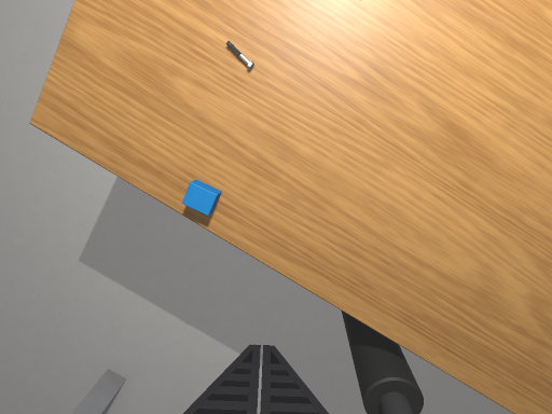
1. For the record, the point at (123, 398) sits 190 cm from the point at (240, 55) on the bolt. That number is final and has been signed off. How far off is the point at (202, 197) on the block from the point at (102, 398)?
Around 157.5 cm
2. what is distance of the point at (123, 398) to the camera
Around 161.2 cm
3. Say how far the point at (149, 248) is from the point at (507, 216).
Around 135.5 cm
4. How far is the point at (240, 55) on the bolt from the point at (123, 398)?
190 cm
